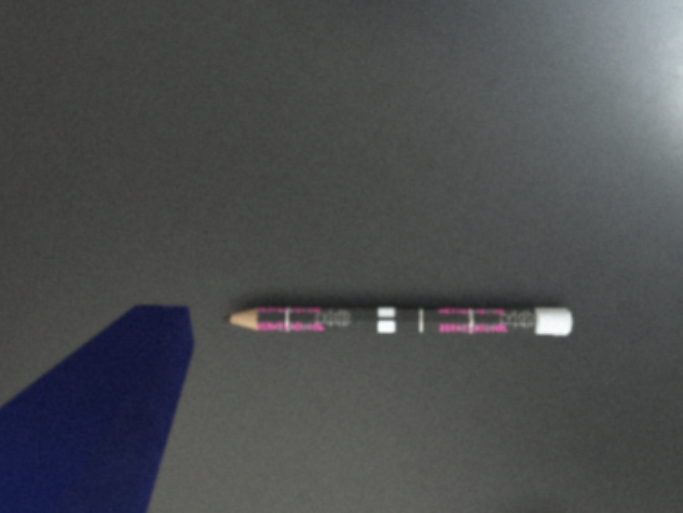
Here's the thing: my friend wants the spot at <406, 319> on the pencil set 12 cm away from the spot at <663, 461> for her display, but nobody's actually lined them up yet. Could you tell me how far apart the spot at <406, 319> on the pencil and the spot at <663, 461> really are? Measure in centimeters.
13.4 cm
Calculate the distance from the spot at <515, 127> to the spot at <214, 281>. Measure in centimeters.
11.7 cm
